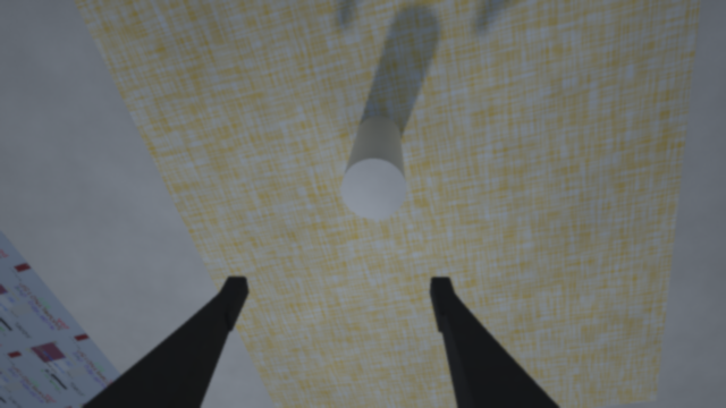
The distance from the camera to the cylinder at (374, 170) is 148 mm.
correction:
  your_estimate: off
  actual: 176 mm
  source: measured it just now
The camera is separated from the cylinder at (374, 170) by 176 mm.
